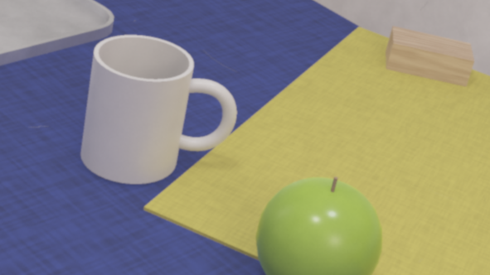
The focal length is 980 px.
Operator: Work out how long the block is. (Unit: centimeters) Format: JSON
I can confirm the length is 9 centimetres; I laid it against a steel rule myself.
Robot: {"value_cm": 9}
